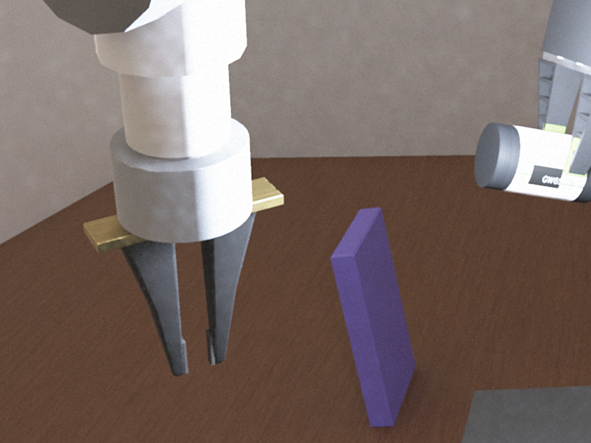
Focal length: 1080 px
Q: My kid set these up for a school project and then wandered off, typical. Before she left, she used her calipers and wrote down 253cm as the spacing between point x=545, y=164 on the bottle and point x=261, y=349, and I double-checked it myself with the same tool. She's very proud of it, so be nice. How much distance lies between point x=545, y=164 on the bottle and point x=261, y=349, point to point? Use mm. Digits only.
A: 2530
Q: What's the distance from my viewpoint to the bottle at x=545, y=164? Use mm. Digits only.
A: 896
